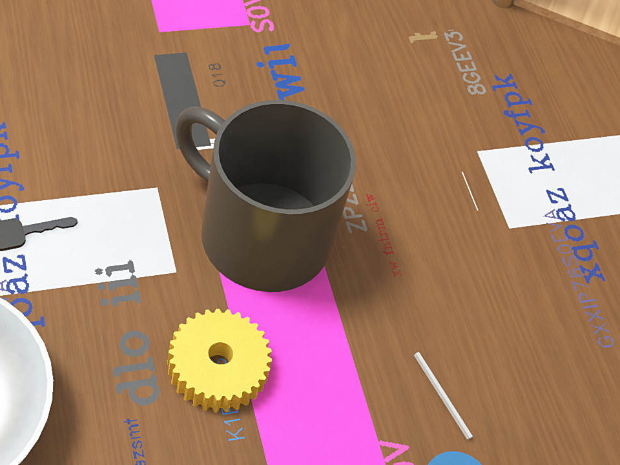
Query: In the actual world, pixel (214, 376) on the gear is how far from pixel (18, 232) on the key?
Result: I get 15.6 centimetres.
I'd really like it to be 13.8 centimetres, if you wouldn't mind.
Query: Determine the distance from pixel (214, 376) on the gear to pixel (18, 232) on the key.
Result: Estimated: 15.6 centimetres.
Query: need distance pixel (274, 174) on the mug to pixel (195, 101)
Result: Straight line: 8.8 centimetres.
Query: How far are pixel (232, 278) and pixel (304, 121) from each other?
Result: Looks like 10.5 centimetres.
